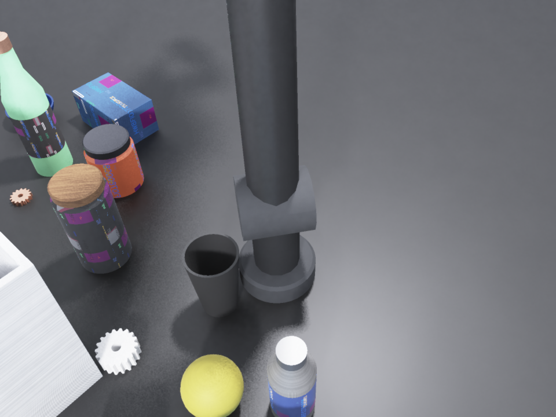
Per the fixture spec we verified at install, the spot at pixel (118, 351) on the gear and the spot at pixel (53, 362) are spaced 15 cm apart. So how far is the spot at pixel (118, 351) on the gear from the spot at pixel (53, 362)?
15 cm.
